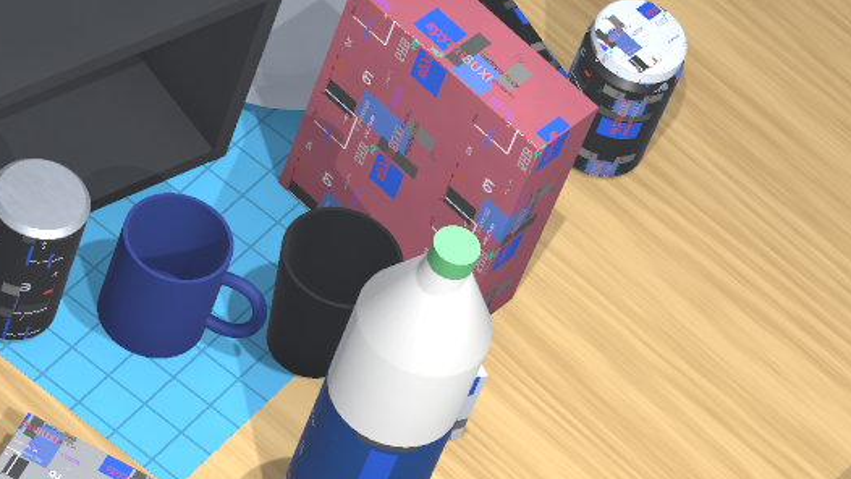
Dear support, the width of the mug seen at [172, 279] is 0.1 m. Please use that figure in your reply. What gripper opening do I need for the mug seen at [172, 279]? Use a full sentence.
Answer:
The physical width of the mug seen at [172, 279] comes out to 0.1 m.
